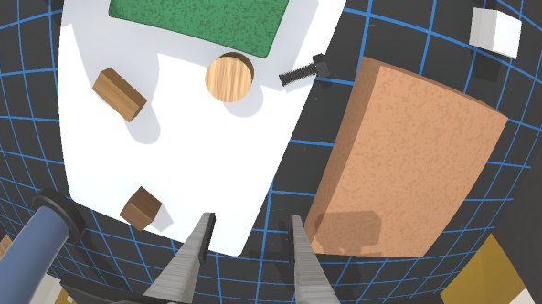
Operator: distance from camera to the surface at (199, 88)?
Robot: 19.4 cm
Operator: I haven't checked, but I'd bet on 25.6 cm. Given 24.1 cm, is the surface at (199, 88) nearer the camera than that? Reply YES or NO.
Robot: YES
